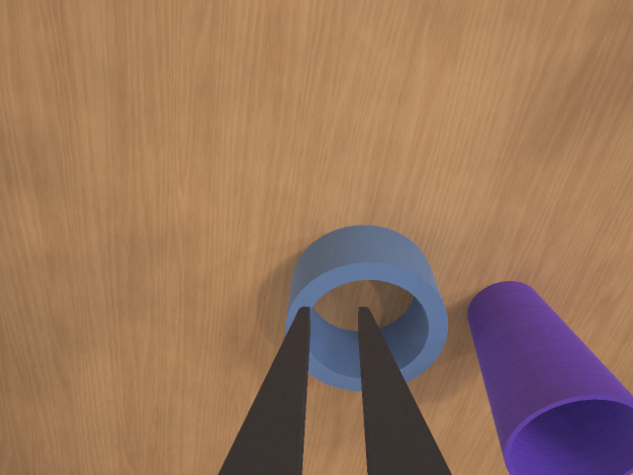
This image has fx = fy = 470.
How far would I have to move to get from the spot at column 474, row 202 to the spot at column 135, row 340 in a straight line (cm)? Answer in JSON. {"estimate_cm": 26.4}
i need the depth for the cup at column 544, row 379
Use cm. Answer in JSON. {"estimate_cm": 23.8}
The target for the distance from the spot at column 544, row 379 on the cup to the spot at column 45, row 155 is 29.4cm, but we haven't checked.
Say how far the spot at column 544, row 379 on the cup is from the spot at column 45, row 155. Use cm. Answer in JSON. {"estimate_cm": 31.2}
